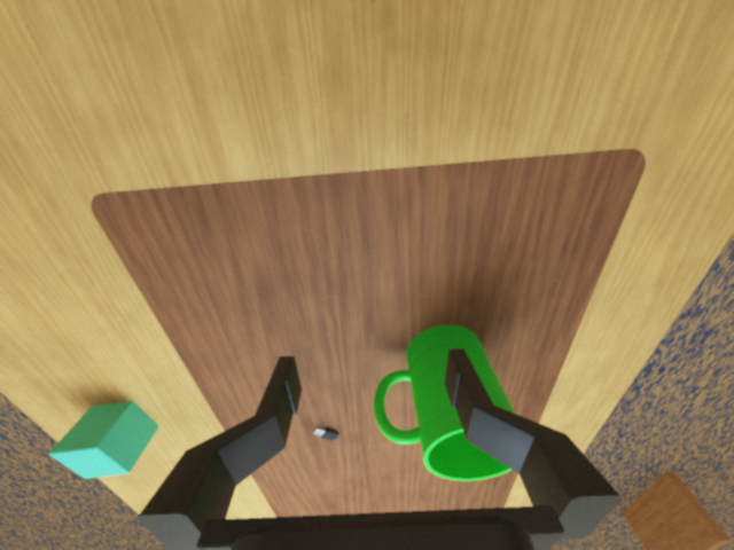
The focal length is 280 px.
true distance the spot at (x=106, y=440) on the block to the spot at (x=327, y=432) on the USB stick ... 23.6 centimeters.
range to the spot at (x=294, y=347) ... 28.9 centimeters.
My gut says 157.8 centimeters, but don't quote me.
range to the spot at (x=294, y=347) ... 28.9 centimeters.
